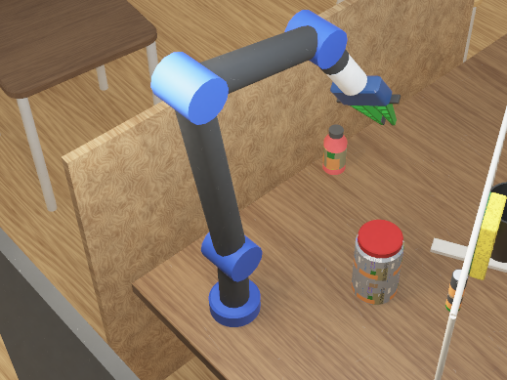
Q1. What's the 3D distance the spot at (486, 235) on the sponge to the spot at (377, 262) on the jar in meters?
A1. 0.32

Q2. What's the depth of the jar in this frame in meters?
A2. 1.52

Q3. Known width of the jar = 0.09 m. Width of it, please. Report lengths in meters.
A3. 0.09

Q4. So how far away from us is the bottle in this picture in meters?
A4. 1.93

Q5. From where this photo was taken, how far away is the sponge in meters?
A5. 1.33

